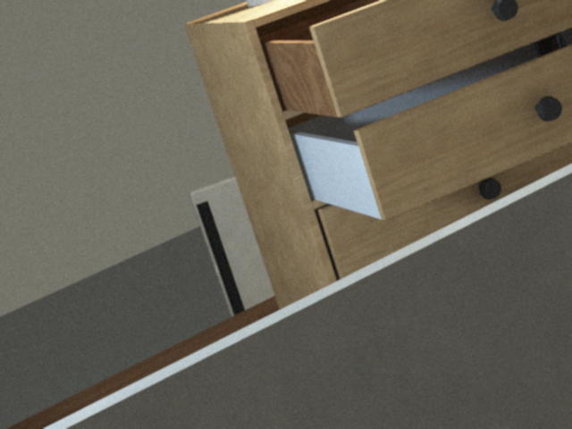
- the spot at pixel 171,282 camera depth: 5.69 meters
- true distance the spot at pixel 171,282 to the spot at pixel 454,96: 4.33 meters
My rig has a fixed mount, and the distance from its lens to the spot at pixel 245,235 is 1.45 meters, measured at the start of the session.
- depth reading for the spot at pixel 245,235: 1.45 meters
